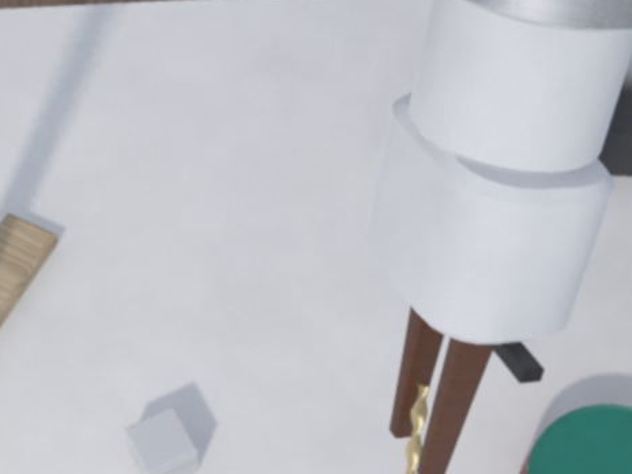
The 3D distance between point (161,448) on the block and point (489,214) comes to 24.5 centimetres.
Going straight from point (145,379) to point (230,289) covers 6.8 centimetres.
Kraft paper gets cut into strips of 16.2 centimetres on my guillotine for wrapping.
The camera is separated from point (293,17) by 76.5 centimetres.
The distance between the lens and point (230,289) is 66.2 centimetres.
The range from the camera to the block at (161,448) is 58.4 centimetres.
